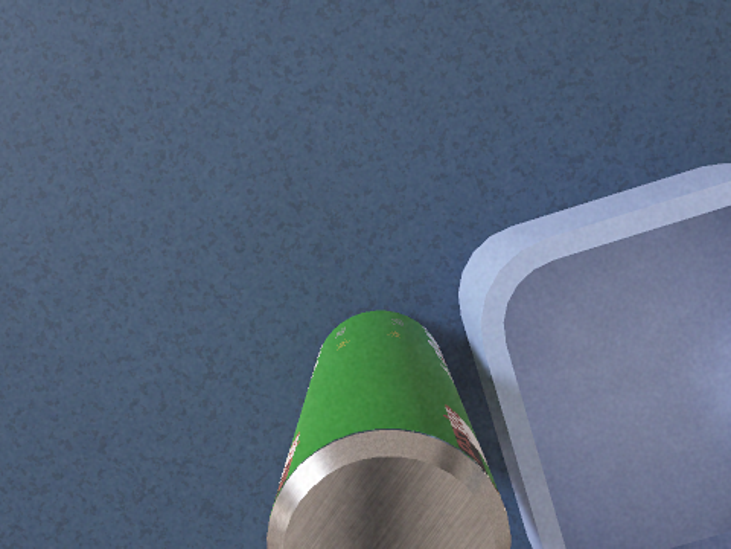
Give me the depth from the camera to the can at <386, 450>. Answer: Roughly 13.1 cm.
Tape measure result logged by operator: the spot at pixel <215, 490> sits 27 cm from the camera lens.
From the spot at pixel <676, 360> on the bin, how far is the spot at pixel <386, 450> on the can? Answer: Roughly 17.7 cm.
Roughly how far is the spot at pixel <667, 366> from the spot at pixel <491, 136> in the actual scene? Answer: Roughly 11.8 cm.
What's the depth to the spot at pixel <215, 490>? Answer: 27 cm.
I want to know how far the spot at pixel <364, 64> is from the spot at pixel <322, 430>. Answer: Roughly 15.5 cm.
